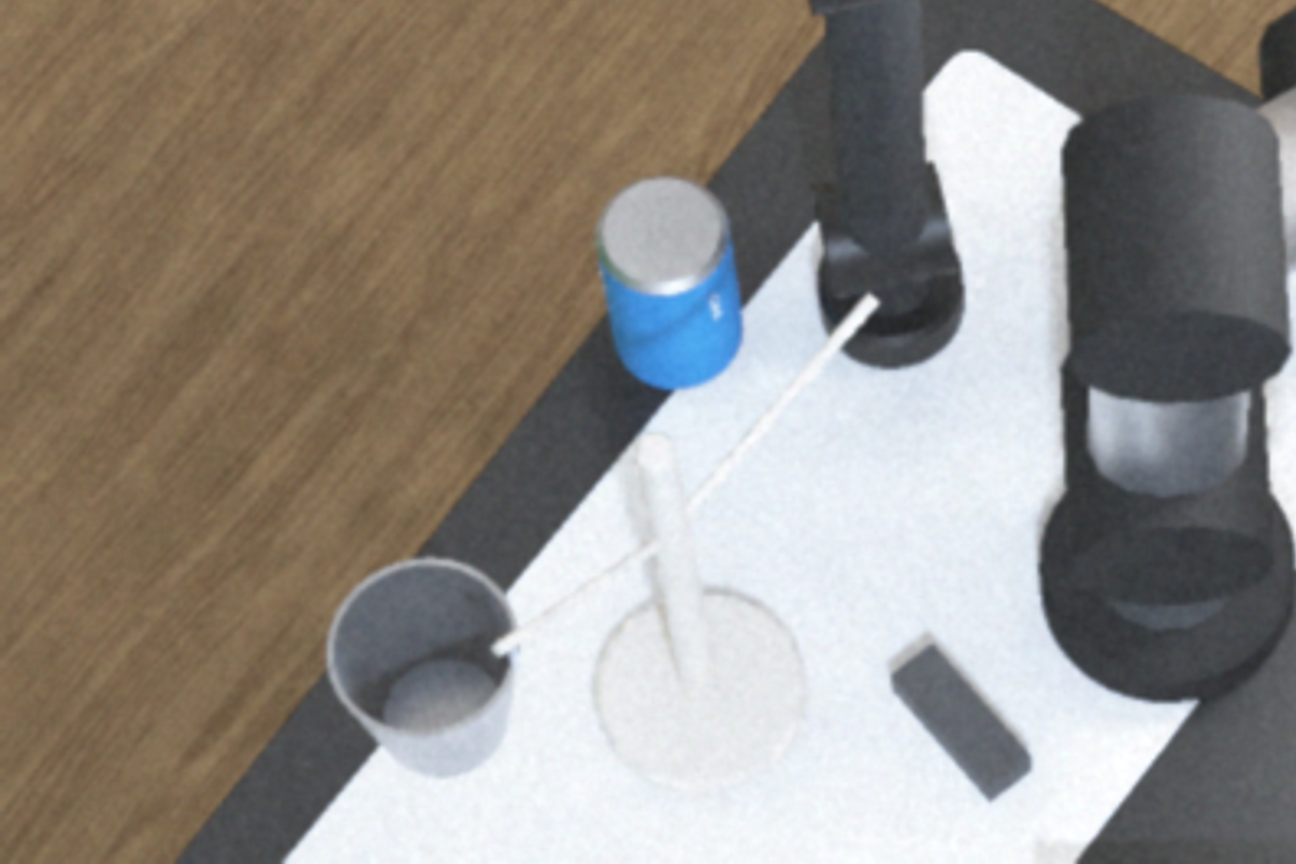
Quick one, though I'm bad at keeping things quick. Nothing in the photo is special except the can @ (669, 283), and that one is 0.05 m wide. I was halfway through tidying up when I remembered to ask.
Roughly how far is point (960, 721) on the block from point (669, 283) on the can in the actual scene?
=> Measured point to point, point (960, 721) on the block and point (669, 283) on the can are 0.21 m apart.
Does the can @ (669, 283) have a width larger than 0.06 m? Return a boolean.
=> false
